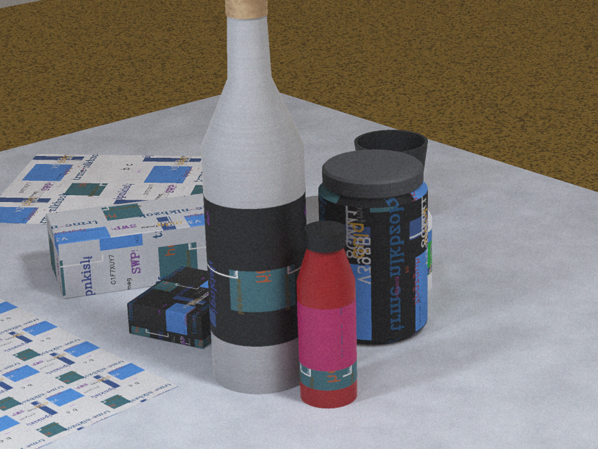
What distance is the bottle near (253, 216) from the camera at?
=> roughly 43.3 in
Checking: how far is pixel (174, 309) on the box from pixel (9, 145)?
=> roughly 136.3 in
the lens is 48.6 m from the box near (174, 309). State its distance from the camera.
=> I think there's been a mix-up: it looks like 48.6 in, not 48.6 m.
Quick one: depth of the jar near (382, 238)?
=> roughly 46.7 in
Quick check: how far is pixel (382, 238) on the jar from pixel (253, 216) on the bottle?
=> roughly 5.2 in
